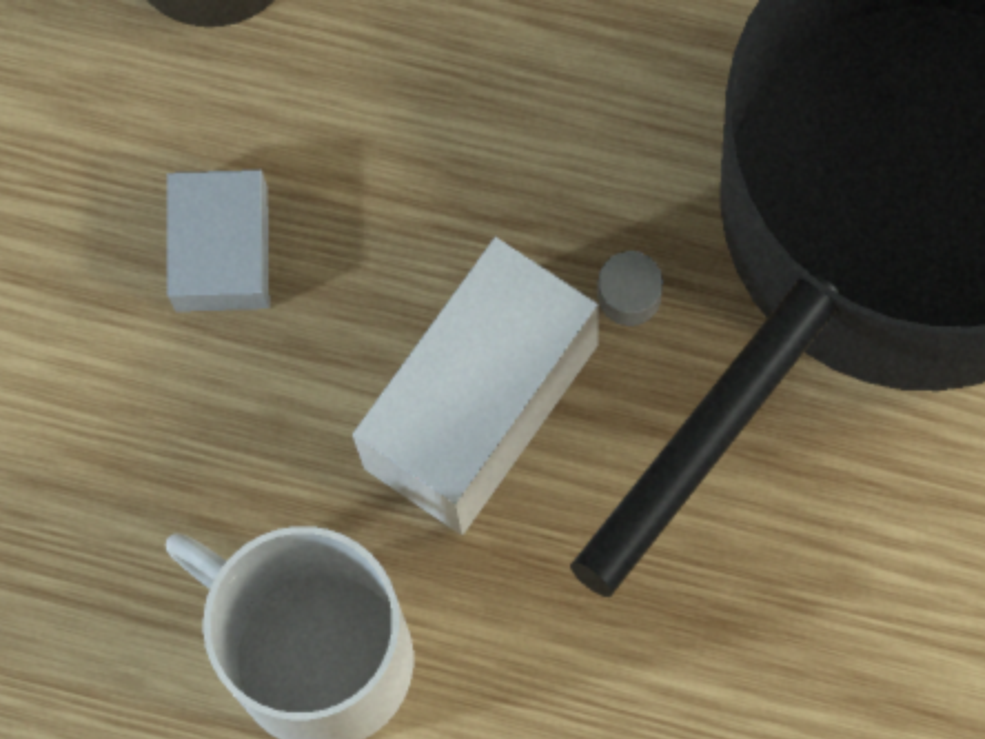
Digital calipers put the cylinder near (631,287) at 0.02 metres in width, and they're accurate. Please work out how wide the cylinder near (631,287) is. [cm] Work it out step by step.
Physical span = 2.0 cm (your figure)
Answer: 2.0 cm
